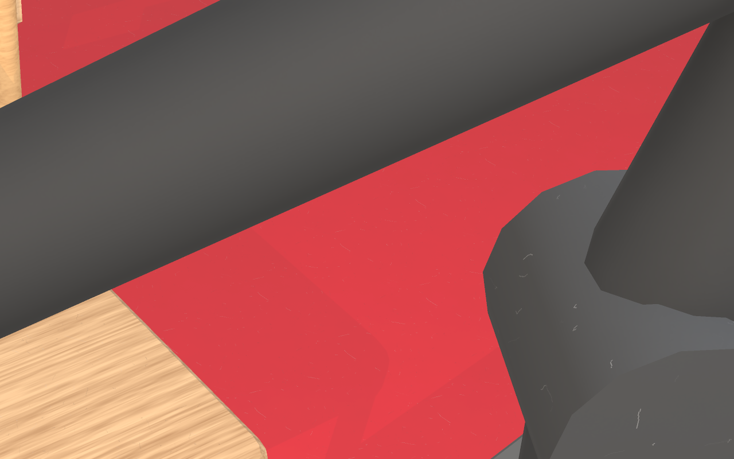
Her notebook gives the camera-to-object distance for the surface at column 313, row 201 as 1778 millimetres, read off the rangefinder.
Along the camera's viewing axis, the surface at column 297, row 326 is 1608 millimetres out.
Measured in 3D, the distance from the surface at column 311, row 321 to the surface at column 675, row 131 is 1323 millimetres.
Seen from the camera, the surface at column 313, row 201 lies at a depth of 1778 millimetres.
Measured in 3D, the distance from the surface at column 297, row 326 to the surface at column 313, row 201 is 212 millimetres.
